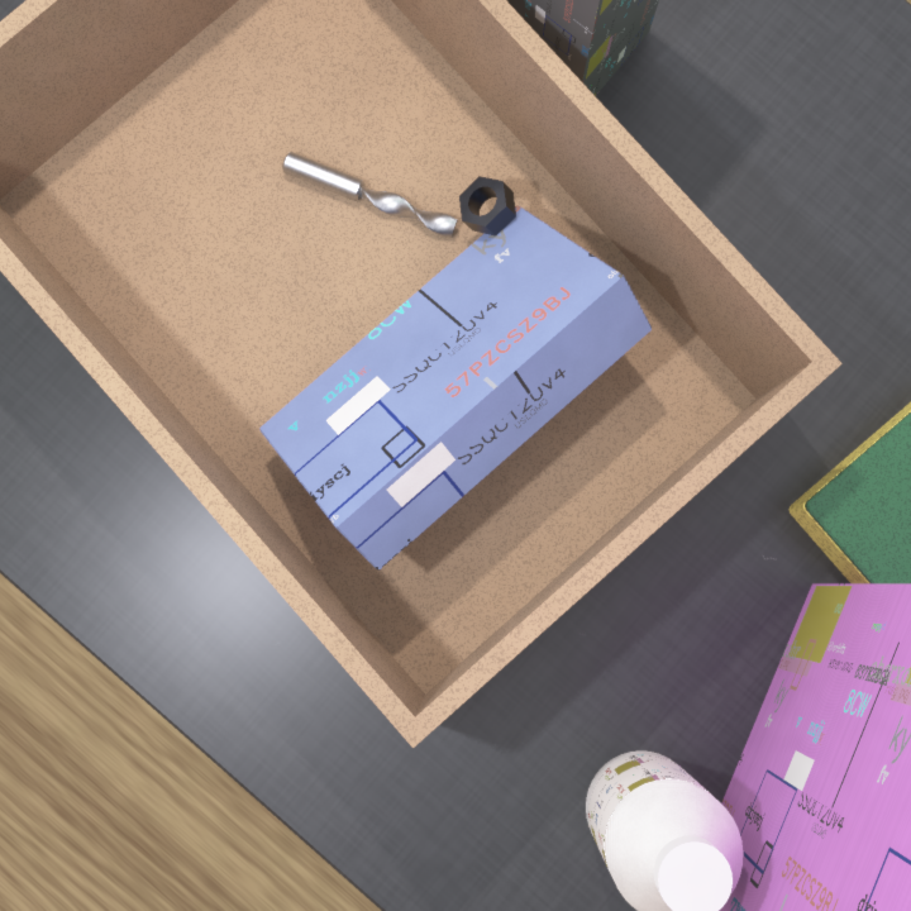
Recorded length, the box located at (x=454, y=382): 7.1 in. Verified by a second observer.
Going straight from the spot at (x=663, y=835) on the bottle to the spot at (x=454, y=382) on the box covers 9 in.
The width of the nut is 1.1 in.
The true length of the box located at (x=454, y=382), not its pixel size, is 7.1 in.
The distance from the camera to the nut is 26.5 in.
